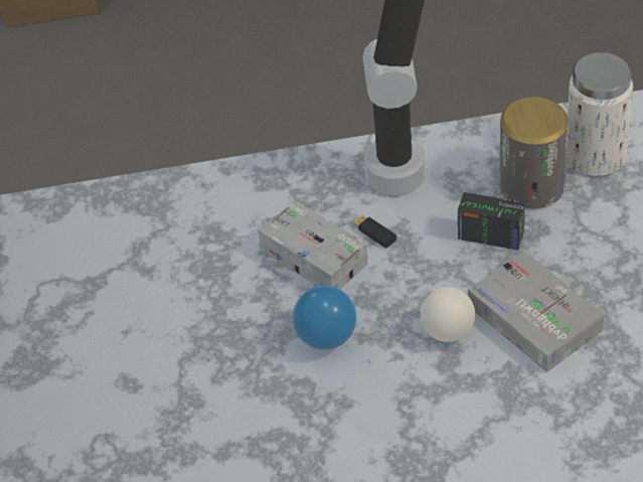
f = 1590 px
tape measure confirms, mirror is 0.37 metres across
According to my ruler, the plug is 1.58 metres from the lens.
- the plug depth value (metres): 1.58
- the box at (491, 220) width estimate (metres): 0.06
